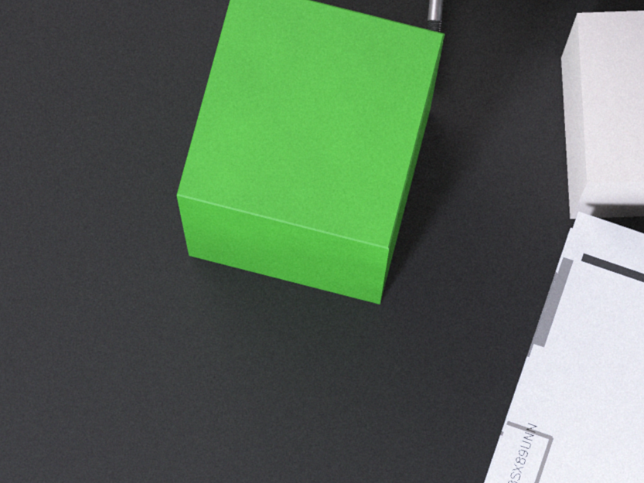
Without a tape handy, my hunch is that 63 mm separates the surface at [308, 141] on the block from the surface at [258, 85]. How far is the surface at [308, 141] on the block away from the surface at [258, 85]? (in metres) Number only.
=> 0.019
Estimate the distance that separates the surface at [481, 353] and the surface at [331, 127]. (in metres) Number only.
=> 0.102
